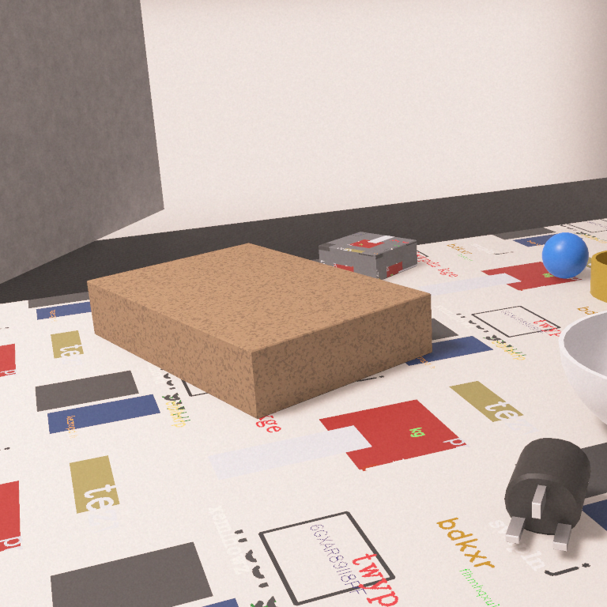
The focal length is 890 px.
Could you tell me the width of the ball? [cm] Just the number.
4.1
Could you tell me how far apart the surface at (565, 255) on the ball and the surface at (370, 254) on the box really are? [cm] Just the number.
18.1
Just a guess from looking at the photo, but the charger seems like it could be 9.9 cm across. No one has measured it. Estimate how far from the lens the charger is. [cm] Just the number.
42.2
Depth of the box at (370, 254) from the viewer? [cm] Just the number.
84.3
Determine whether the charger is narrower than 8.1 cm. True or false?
True.
